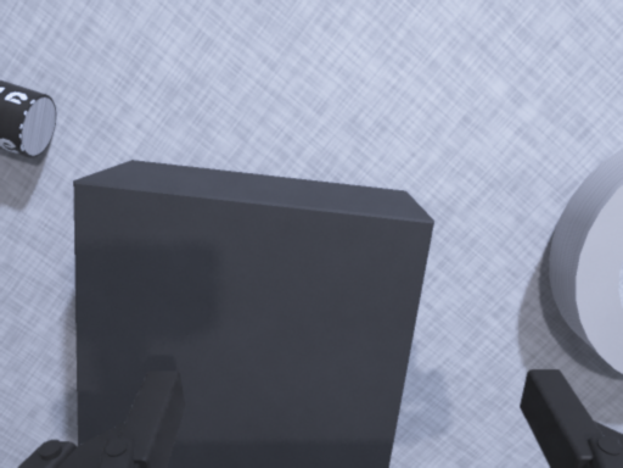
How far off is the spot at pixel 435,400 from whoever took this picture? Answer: The depth of the spot at pixel 435,400 is 0.243 metres.
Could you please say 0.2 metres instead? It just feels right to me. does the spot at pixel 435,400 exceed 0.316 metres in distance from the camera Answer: Nope.
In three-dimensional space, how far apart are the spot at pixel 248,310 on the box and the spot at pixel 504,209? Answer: The segment joining the spot at pixel 248,310 on the box and the spot at pixel 504,209 has a length of 0.121 metres.
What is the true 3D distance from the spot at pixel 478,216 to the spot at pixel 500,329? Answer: Taking depth into account, the spot at pixel 478,216 and the spot at pixel 500,329 are 0.057 metres apart.
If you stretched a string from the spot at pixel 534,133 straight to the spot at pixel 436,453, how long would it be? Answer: The vector from the spot at pixel 534,133 to the spot at pixel 436,453 has a length of 0.162 metres.
